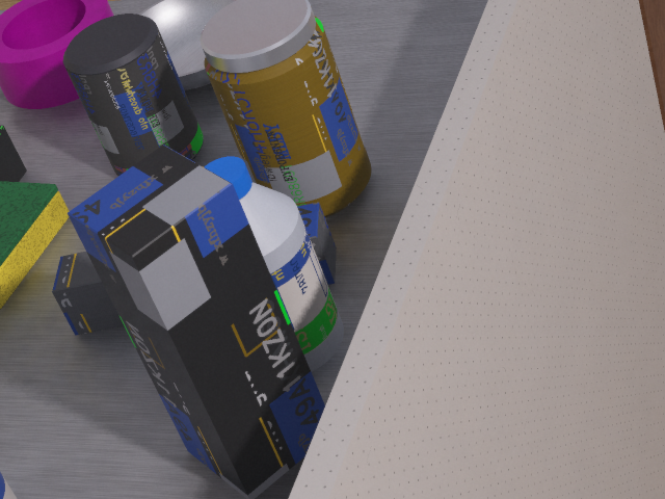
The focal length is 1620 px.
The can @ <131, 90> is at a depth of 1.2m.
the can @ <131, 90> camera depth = 1.2m
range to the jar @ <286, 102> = 1.09m
